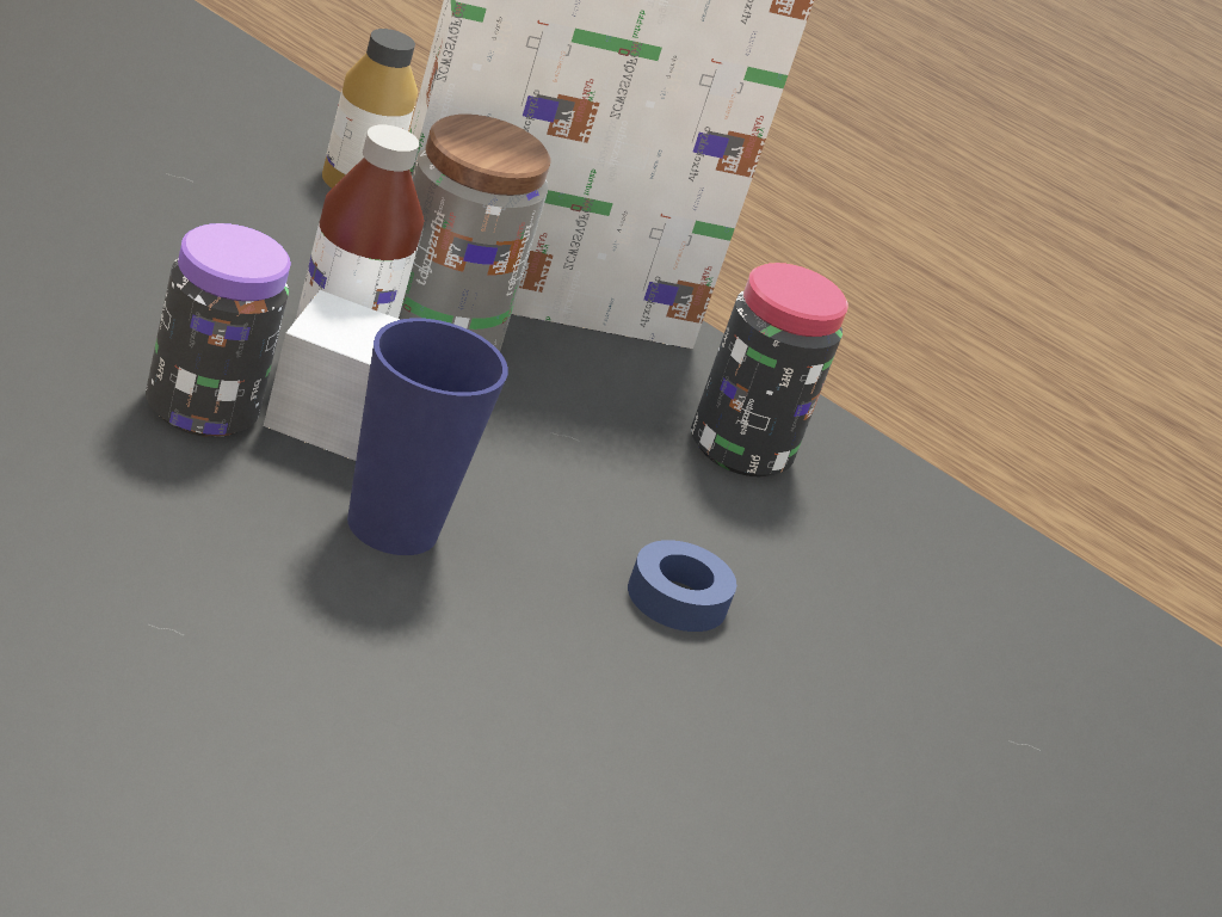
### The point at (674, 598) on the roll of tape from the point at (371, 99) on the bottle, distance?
~0.46 metres

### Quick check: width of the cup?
~0.06 metres

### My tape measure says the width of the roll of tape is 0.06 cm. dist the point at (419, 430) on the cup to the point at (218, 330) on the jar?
~0.14 metres

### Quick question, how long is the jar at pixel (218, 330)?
~0.12 metres

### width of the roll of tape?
That 0.06 cm doesn't fit this picture. I'd estimate 0.06 metres.

